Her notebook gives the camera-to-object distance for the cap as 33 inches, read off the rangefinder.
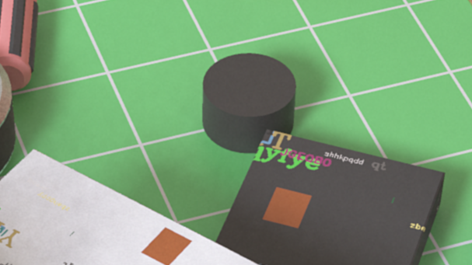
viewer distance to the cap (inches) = 33
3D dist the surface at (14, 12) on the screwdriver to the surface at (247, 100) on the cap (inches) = 5
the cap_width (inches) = 1.7
